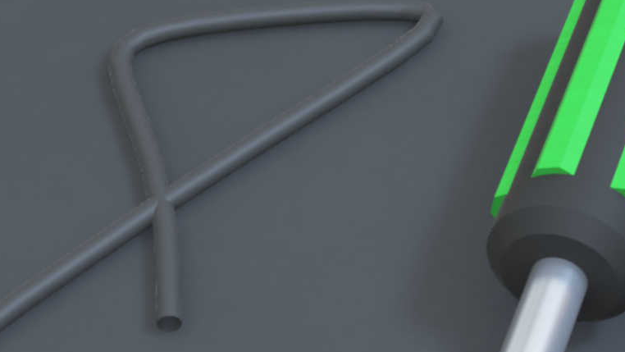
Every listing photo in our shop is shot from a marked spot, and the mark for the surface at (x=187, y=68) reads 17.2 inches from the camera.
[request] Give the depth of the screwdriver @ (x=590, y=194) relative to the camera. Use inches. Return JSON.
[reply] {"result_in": 14.9}
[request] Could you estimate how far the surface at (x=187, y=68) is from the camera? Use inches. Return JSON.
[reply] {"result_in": 17.2}
